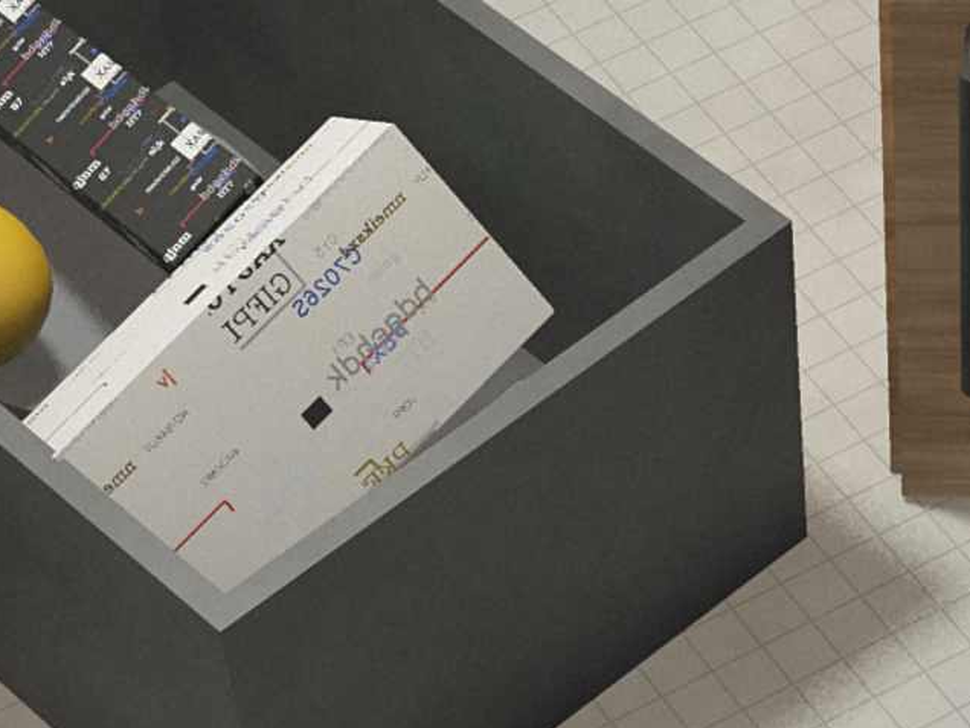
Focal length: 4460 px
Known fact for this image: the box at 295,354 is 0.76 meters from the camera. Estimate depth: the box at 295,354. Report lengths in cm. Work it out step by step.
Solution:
Distance = 76.0 cm (from the question)
There's nothing to calculate: the depth is 76.0 cm.
